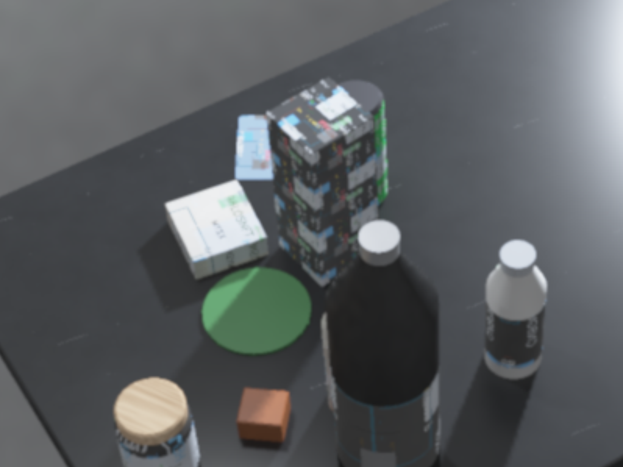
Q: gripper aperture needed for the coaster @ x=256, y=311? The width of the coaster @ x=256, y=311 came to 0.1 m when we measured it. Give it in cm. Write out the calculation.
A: Real span = 10.0 cm, as given
So the width is 10.0 cm.
